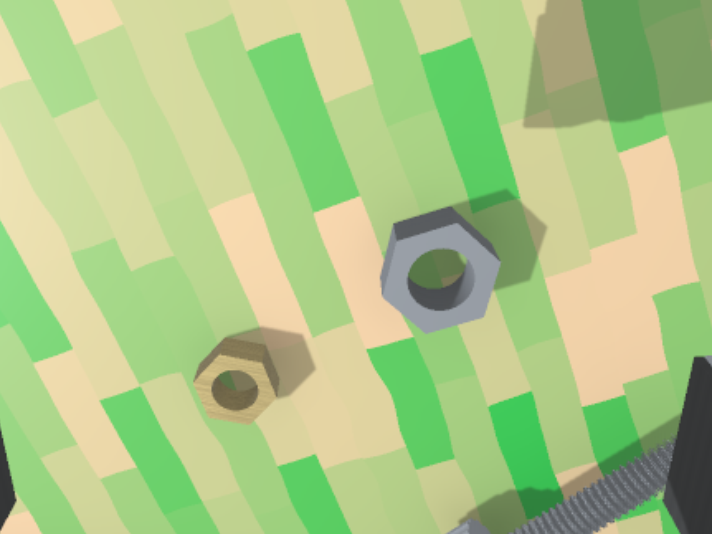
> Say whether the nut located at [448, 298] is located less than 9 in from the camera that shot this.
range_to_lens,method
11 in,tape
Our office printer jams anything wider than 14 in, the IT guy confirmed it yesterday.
no
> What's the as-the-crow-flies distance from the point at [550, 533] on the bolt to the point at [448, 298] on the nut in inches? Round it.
Straight-line distance, the point at [550, 533] on the bolt to the point at [448, 298] on the nut: 4 in.
